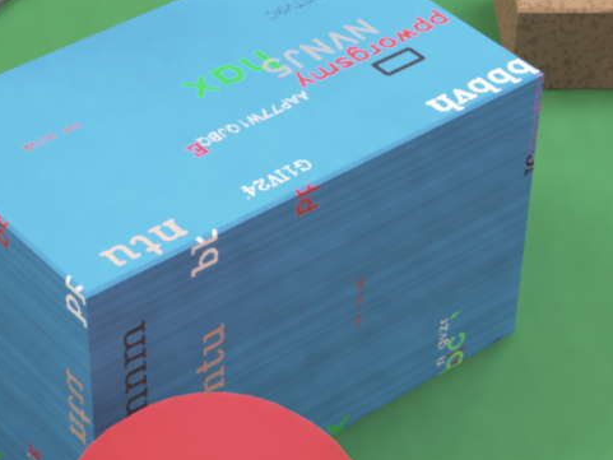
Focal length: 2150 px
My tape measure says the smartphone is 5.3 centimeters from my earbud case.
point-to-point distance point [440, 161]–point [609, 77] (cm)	14.6
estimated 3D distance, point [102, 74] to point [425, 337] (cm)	9.6
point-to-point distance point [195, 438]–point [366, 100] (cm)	10
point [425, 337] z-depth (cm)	49.2
